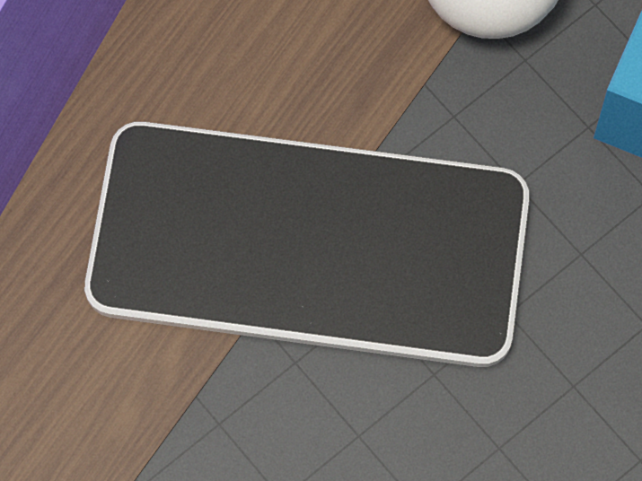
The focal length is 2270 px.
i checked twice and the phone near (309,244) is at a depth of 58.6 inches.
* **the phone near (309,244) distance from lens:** 58.6 inches
